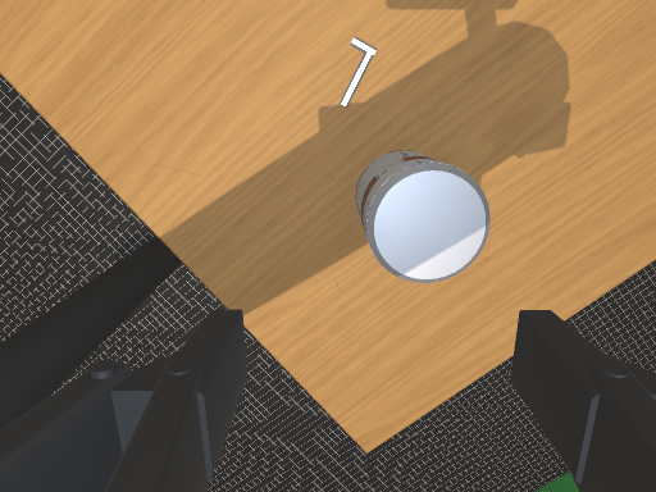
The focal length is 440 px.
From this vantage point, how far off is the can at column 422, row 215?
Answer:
259 mm
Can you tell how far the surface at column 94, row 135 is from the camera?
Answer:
352 mm
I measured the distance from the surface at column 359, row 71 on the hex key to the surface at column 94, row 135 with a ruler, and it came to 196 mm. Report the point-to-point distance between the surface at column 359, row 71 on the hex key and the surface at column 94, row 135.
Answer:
196 mm
